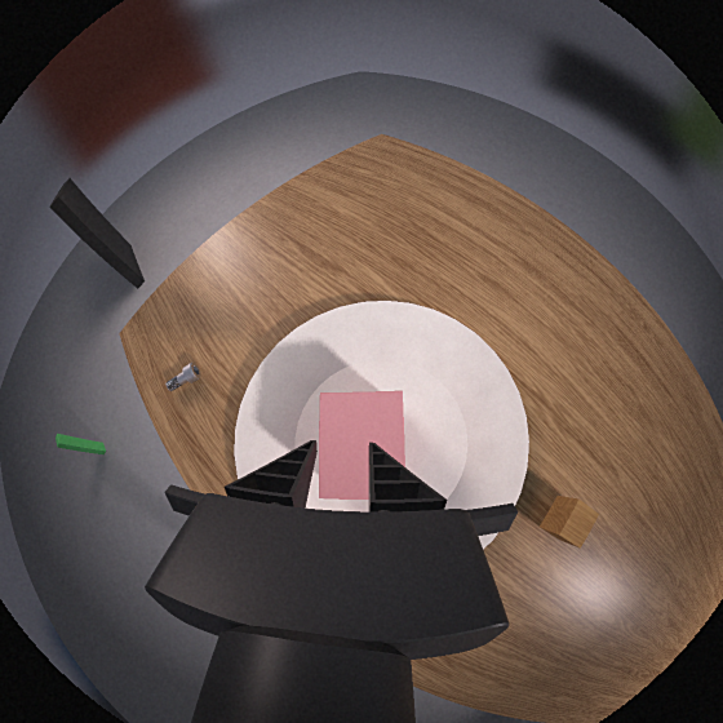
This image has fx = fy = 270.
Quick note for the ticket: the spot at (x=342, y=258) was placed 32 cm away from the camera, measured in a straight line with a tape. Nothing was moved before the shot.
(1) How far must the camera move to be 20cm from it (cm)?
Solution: It works out to 12cm.
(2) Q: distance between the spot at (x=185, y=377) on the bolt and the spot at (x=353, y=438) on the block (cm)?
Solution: Straight line: 21.5cm.
